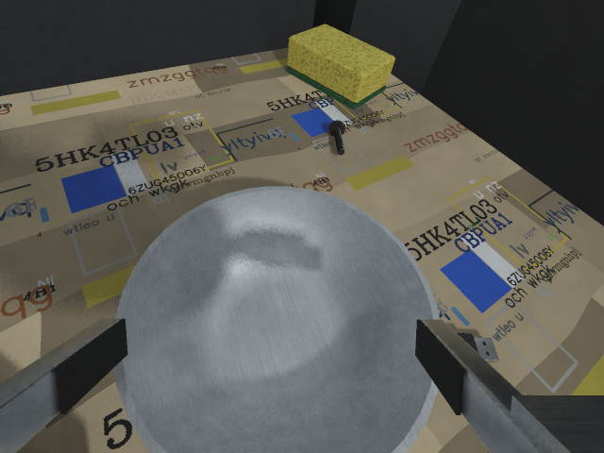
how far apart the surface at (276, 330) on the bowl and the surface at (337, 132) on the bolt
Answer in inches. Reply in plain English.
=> I'd say 6.8 in.
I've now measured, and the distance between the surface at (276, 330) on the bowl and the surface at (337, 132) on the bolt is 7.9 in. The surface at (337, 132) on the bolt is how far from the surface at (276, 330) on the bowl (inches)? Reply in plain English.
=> I get 7.9 in.
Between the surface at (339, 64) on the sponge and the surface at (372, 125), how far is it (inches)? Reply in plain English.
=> 2.9 in
